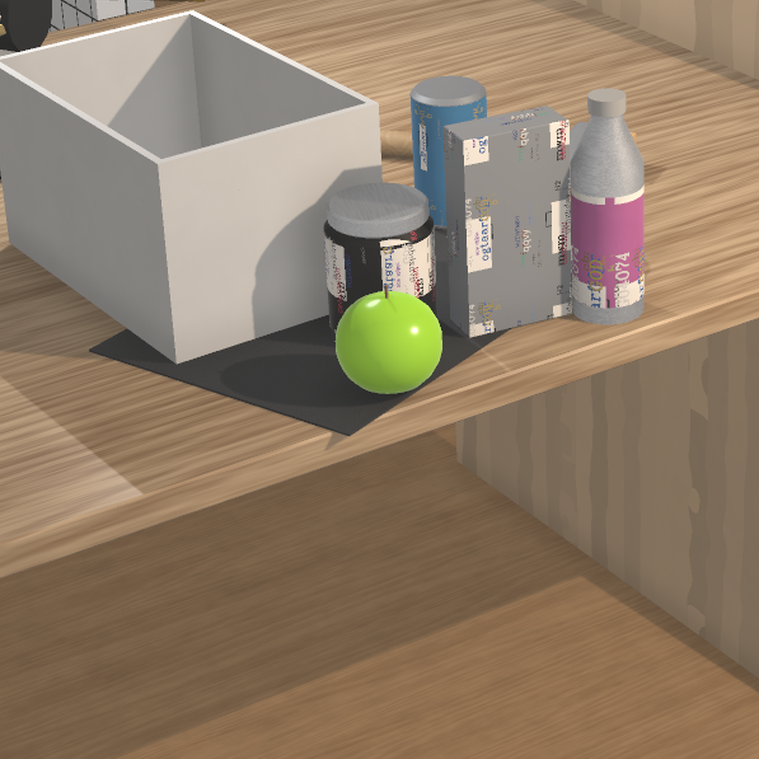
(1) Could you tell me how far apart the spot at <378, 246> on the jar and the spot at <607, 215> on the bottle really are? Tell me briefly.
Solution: About 0.6 feet.
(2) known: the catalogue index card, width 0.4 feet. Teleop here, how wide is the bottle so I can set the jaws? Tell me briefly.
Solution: Something like 0.2 feet.
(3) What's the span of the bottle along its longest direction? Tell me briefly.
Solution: Probably 0.6 feet.
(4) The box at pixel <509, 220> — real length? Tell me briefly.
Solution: I'd put the box at pixel <509, 220> at 0.6 feet.
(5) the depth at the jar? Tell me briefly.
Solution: It's roughly 6.1 feet from the lens.
